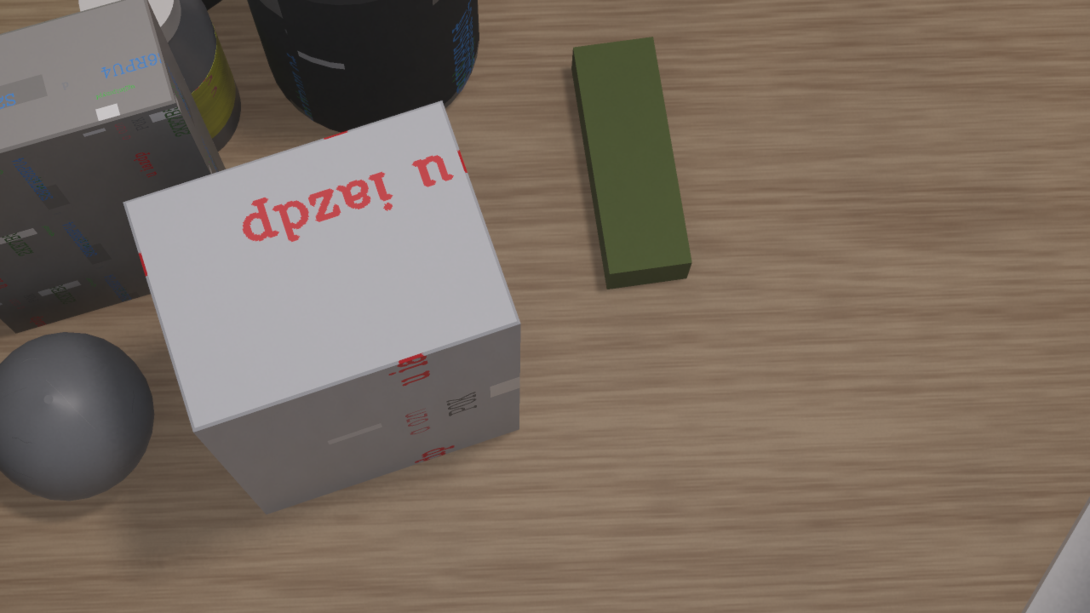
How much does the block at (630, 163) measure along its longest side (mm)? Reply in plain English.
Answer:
Along its longest axis, the block at (630, 163) measures 88 millimetres.
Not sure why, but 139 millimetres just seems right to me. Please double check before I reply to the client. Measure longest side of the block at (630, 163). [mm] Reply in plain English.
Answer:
The overall length of the block at (630, 163) works out to 88 millimetres.
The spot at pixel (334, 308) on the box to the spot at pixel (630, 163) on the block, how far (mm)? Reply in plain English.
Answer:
From the spot at pixel (334, 308) on the box to the spot at pixel (630, 163) on the block it is 186 millimetres.
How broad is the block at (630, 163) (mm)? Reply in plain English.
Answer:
The physical width of the block at (630, 163) comes out to 31 millimetres.
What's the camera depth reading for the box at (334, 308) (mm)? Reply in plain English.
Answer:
The box at (334, 308) sits 526 millimetres from the camera.
